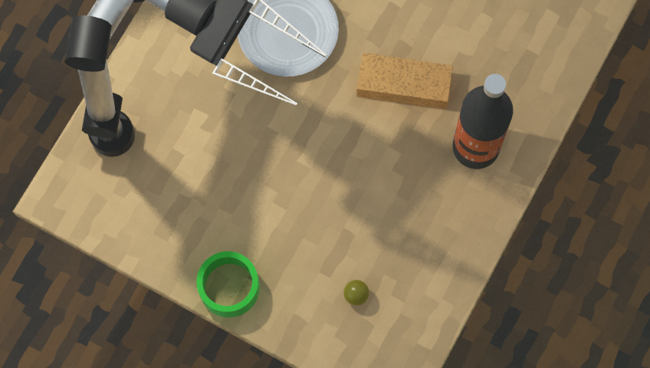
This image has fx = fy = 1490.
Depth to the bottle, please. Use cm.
217
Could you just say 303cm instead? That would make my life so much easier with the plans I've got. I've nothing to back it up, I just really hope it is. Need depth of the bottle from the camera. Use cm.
217
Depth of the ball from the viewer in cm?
227
